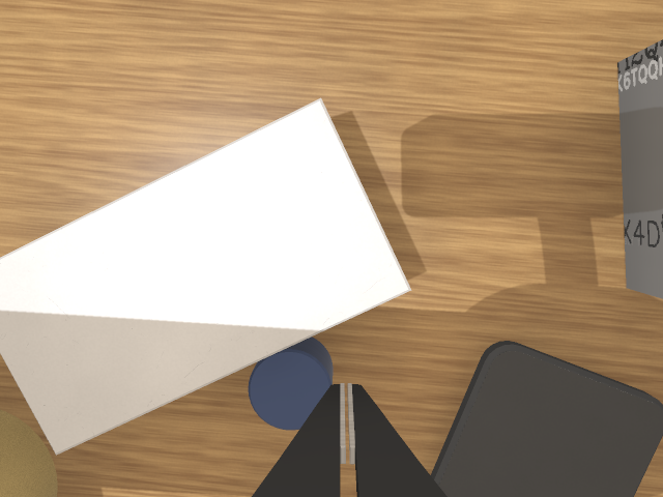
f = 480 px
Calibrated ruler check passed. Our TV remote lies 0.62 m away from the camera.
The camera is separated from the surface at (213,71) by 0.18 m.
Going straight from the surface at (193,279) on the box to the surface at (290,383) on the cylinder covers 0.05 m.
